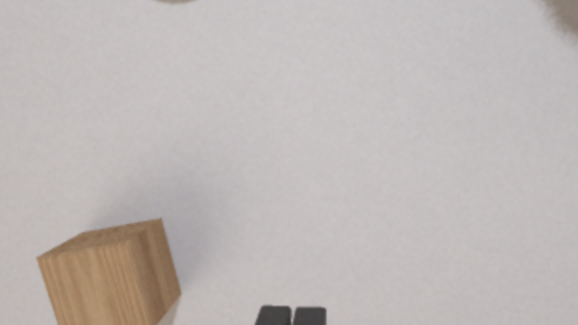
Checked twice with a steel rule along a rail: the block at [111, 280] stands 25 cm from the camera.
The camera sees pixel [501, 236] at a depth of 27 cm.
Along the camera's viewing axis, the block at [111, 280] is 25 cm out.
